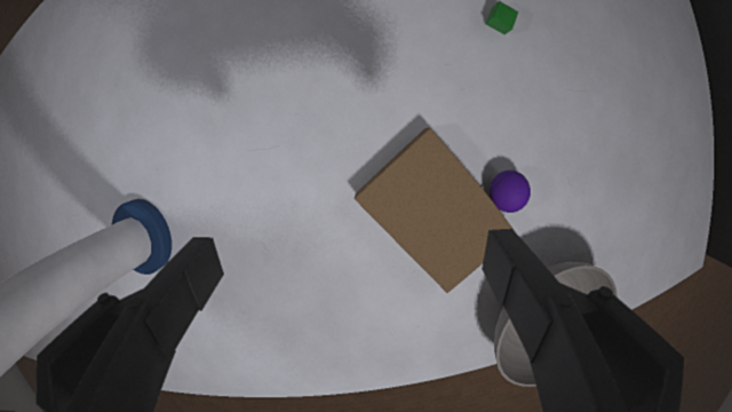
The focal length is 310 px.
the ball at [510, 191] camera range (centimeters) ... 24.4
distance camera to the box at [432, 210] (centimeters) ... 26
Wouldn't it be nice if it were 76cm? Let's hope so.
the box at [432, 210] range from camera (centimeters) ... 26
